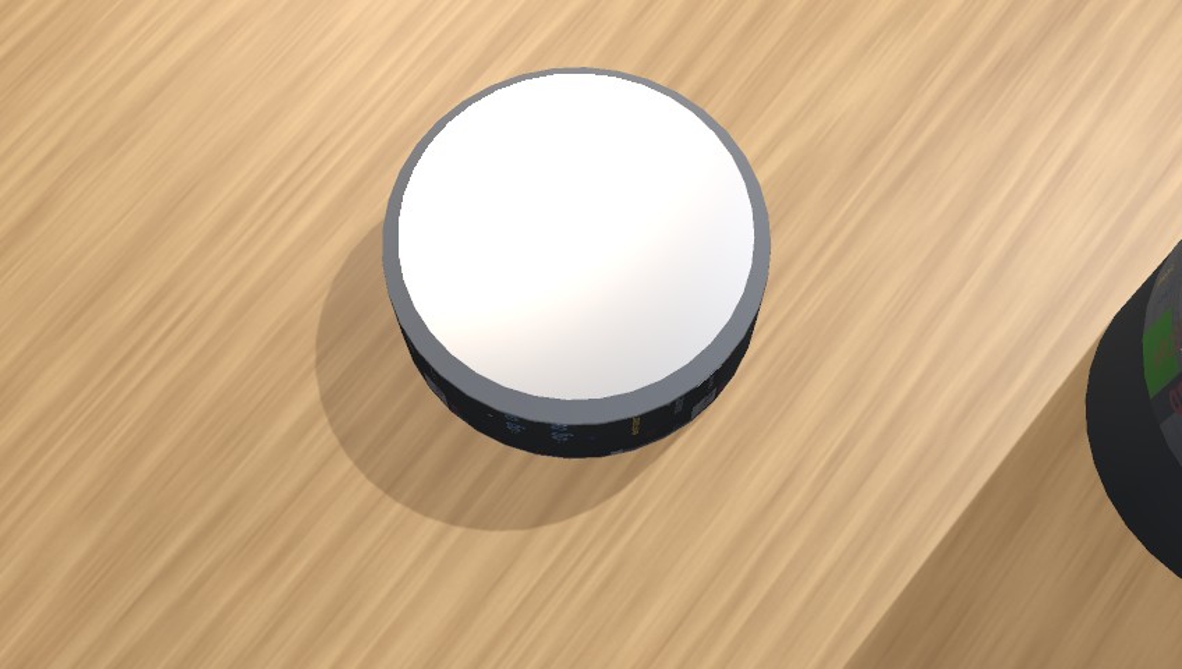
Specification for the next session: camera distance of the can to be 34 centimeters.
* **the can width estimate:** 8.3 centimeters
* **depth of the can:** 32.8 centimeters
